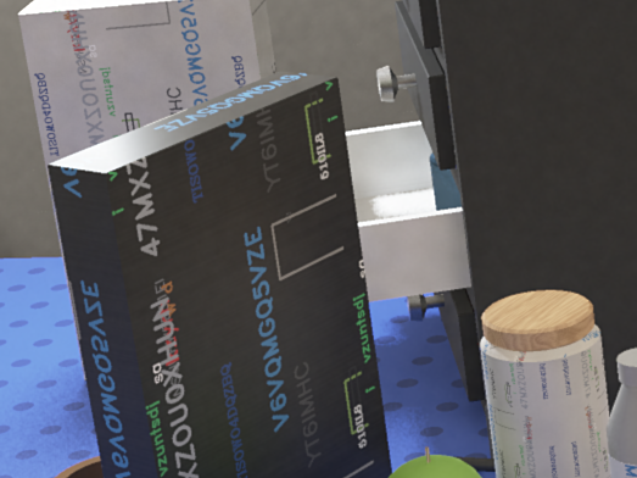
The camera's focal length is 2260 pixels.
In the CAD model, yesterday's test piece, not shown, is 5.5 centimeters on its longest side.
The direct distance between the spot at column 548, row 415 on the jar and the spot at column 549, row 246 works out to 20 centimeters.
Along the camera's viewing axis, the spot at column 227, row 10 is 173 centimeters out.
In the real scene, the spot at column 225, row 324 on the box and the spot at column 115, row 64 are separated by 38 centimeters, point to point.
